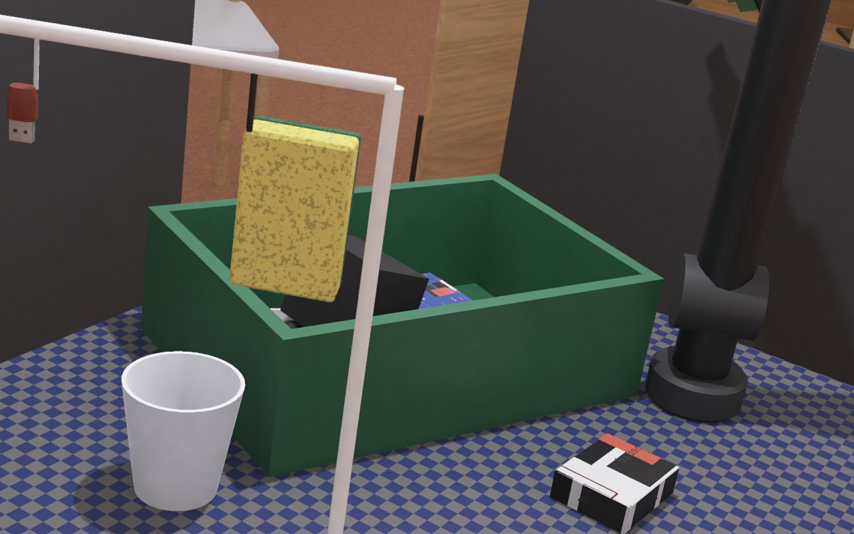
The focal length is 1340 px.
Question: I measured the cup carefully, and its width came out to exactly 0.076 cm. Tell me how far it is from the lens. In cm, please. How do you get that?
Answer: 0.076 cm can't be right, so I'll go by the picture.
Physical size ≈ 7.6 cm
Opposite edges: (128, 436), (234, 424)
Size in pixels = √((234 - 128)² + (436 - 424)²) = 107 px
Distance = focal length · physical size / size in pixels = 1340 · 7.6 / 107 = 95.2 cm
